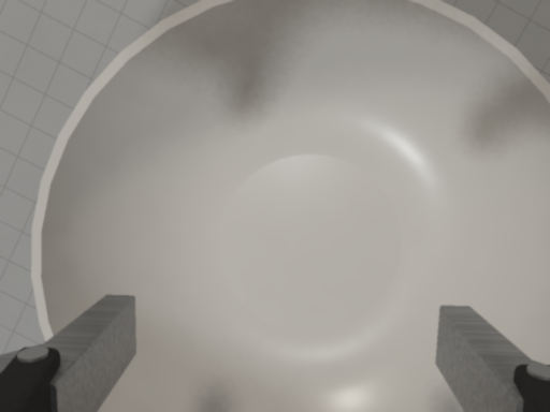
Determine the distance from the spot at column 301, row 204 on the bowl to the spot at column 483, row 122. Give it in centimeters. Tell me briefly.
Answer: ~6.9 cm
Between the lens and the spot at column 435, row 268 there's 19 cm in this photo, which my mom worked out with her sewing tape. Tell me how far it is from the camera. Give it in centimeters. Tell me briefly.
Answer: 19 cm.
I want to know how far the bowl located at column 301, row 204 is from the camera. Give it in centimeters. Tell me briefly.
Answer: 18.9 cm.
